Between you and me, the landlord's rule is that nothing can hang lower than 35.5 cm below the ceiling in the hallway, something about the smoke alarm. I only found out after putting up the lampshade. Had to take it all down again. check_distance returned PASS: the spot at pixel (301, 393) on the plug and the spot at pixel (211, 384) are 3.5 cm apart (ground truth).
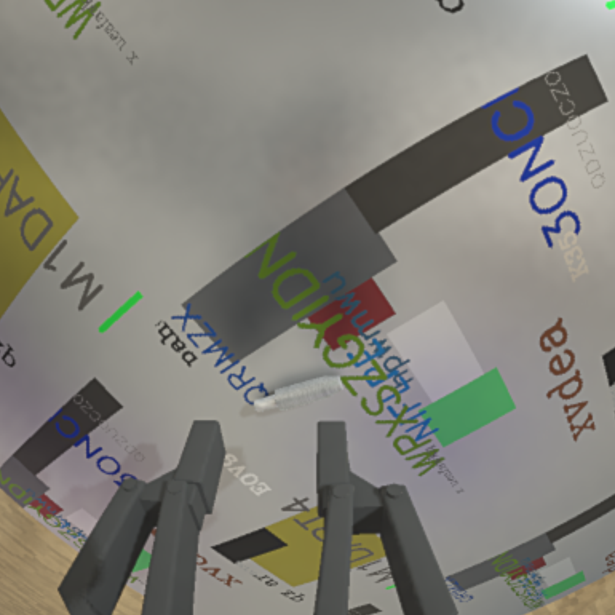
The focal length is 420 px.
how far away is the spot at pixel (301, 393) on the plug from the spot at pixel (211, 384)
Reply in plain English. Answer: The 3D distance between the spot at pixel (301, 393) on the plug and the spot at pixel (211, 384) comes to 3.5 cm.
